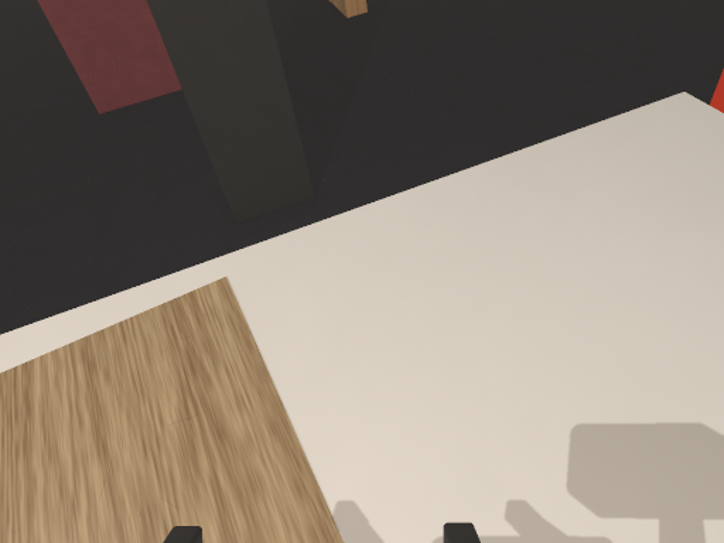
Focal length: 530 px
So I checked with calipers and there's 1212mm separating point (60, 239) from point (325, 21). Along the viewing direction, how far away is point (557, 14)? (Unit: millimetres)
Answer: Roughly 1731mm
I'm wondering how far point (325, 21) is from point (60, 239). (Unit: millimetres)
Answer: 1212mm
